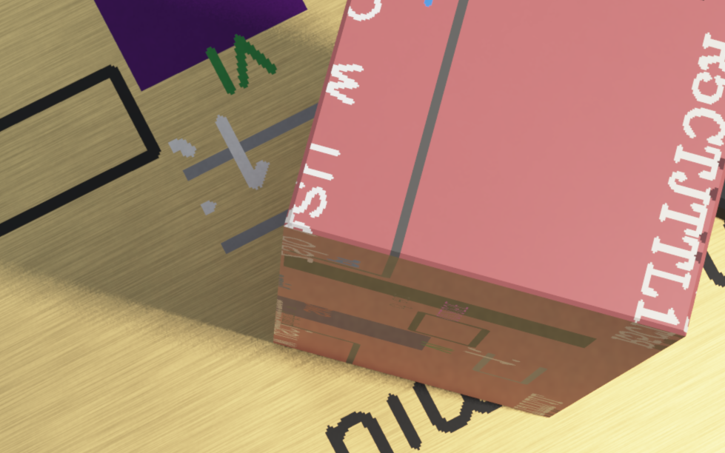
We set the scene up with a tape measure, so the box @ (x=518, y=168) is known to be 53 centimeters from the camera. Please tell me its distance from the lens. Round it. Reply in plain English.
53 centimeters from the camera.

